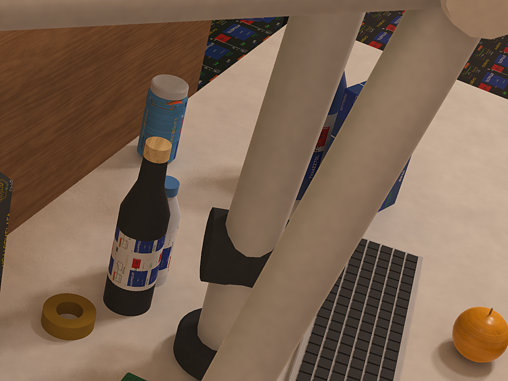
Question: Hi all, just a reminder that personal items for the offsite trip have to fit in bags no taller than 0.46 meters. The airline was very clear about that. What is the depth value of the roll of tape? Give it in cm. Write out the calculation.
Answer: Real size ≈ 6.2 cm
Opposite edges: (42, 312), (94, 321)
Apparent size = √((94 - 42)² + (321 - 312)²) = 53 px
Focal length ≈ 1060 px
Depth = focal length × real size / apparent size = 1060 × 6.2 / 53 = 124.0 cm
